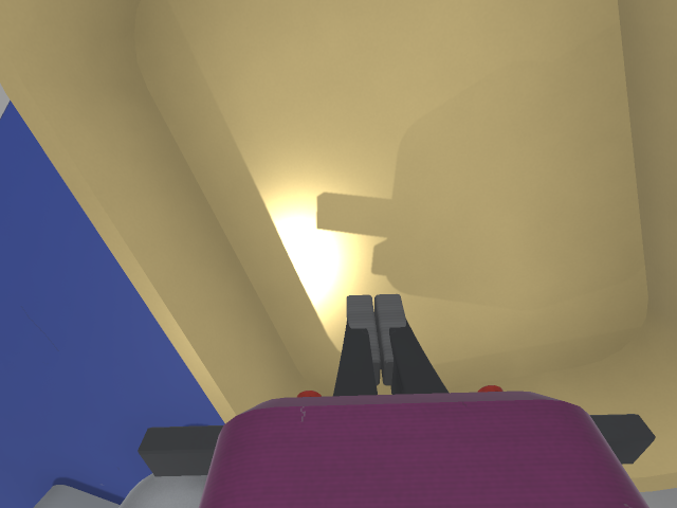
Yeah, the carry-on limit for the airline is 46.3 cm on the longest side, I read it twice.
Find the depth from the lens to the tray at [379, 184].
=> ~11.8 cm.
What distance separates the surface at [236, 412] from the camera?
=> ~11.4 cm.
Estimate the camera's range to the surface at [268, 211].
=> ~12.9 cm.
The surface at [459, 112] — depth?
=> ~10.5 cm.
